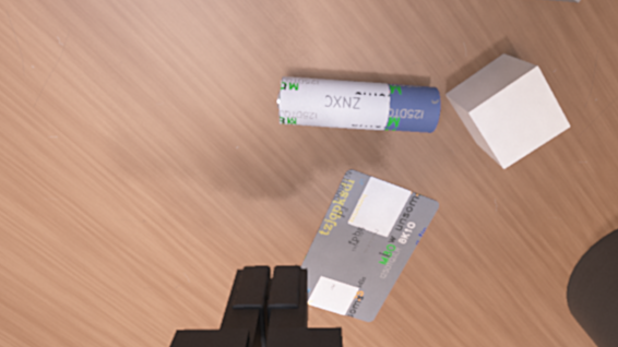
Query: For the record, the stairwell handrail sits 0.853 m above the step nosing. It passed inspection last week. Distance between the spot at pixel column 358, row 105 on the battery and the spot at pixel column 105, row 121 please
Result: Roughly 0.119 m in a straight line.
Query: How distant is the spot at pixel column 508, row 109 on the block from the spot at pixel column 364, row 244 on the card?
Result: It's about 0.104 m.
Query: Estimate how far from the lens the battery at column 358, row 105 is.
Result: The depth is 0.189 m.
